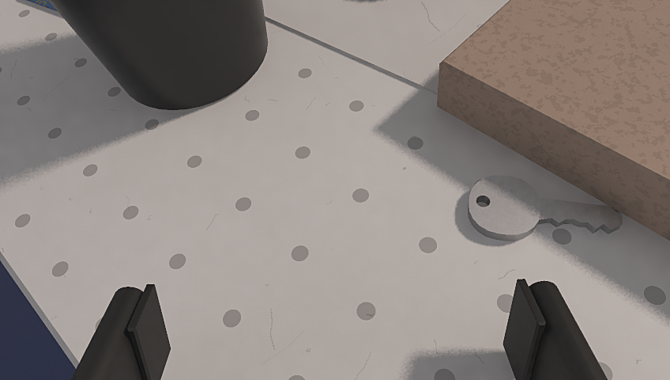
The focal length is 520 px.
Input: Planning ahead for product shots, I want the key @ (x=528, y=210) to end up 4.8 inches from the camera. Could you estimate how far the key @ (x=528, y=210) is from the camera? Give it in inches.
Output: 5.8
